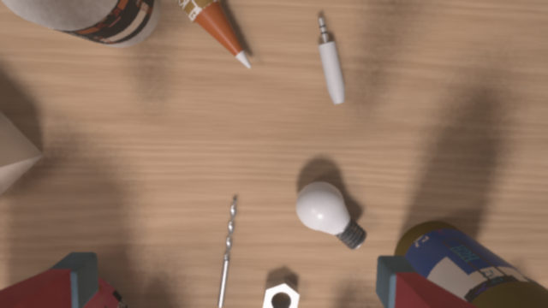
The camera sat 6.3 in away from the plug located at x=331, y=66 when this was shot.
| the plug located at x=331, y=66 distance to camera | 6.3 in |
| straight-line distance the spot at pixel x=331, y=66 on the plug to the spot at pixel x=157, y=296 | 4.9 in |
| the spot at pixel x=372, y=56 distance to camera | 6.6 in |
